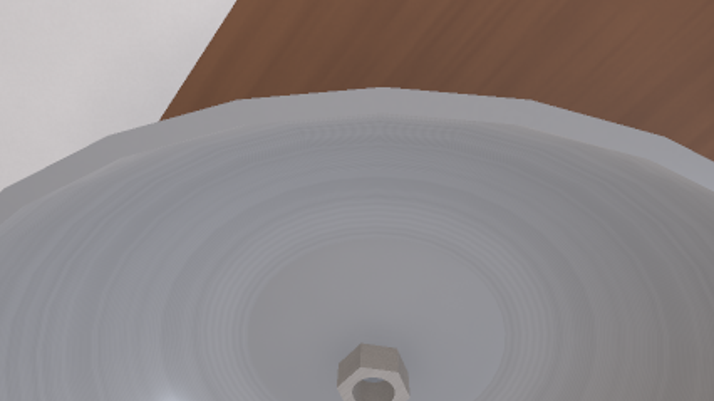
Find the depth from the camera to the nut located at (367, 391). 15.9 centimeters
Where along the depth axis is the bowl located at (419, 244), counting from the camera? 13.9 centimeters
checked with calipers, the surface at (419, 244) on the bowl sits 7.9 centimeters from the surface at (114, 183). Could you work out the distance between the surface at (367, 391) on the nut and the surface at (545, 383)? 5.5 centimeters
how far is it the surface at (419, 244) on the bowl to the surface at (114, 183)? 7.9 centimeters
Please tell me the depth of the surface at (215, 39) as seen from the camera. 12.1 centimeters
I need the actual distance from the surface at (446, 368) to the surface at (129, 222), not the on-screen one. 10.3 centimeters
